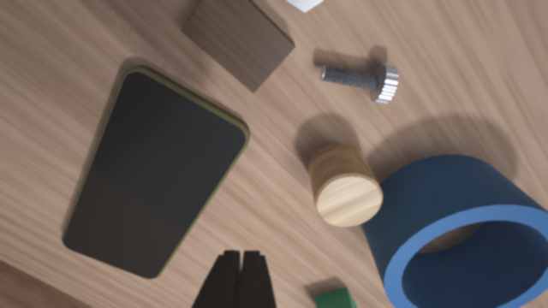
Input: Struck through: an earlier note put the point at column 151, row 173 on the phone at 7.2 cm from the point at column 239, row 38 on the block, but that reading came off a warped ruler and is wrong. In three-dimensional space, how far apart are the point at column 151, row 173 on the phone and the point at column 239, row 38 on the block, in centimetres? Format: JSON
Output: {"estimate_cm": 9.7}
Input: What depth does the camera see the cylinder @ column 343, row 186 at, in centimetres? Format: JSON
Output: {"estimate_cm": 14.6}
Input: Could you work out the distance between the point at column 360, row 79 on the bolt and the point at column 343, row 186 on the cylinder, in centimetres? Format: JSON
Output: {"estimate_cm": 5.3}
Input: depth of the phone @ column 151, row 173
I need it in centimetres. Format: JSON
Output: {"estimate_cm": 17.6}
